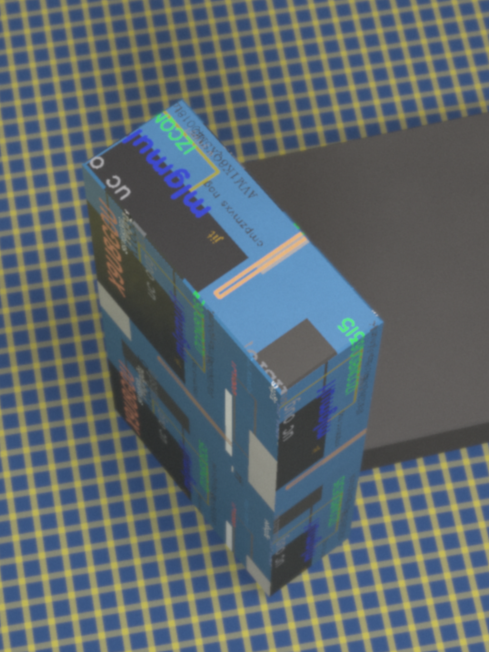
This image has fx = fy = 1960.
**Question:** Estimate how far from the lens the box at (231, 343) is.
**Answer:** 53.7 cm

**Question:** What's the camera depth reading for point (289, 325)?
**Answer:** 53.5 cm

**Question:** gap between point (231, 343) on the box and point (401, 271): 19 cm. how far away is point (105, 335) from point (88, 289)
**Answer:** 8.2 cm

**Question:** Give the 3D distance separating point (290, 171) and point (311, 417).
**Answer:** 19.5 cm

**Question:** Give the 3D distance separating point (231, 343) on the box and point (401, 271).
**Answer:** 19 cm

